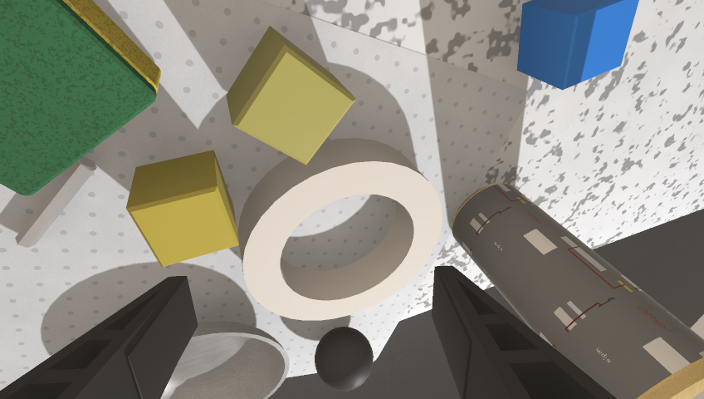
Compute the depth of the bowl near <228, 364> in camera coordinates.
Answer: Estimated at 9.7 inches.
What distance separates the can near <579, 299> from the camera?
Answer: The camera is 6.5 inches from the can near <579, 299>.
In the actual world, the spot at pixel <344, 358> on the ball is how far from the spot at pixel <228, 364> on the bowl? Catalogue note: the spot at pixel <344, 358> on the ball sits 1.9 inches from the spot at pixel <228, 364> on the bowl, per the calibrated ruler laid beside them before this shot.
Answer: 1.9 inches
